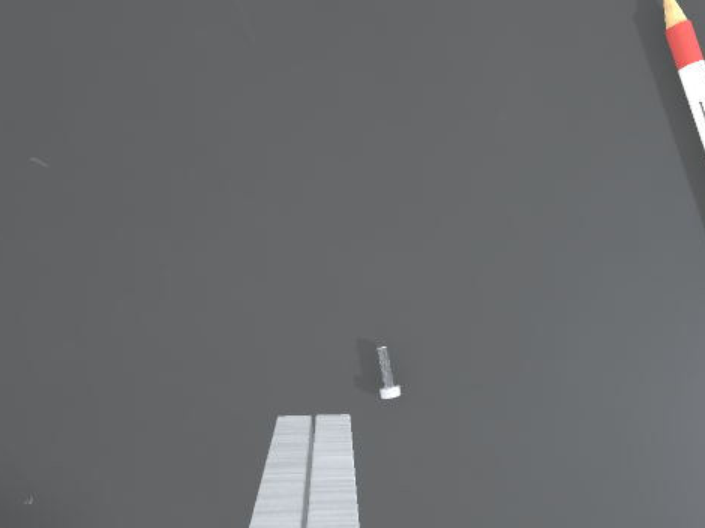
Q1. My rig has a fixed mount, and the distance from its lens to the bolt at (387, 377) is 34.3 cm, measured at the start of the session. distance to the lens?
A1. 34.3 cm.

